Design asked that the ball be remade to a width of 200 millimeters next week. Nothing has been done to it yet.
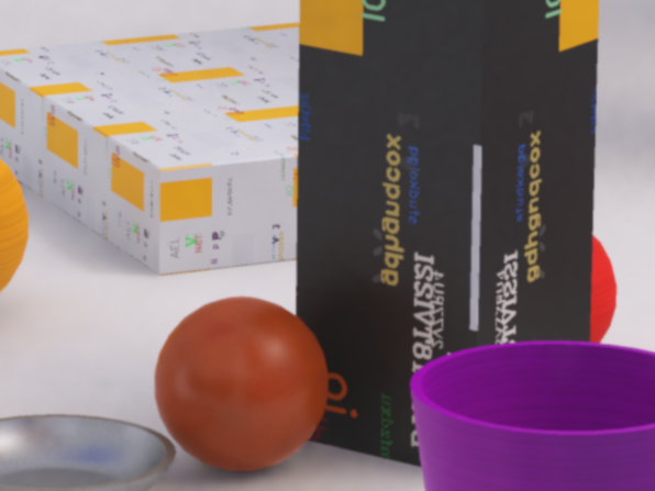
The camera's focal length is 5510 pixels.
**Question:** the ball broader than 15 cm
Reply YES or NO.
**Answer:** NO

